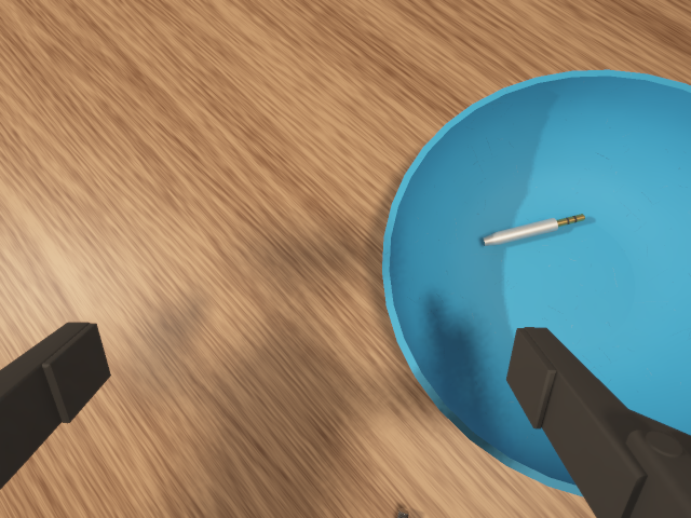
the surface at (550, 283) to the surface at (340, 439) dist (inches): 5
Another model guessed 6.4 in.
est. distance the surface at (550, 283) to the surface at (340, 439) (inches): 5
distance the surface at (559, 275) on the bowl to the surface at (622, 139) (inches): 2.7
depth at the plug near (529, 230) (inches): 7.3
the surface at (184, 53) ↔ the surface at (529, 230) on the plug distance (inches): 9.4
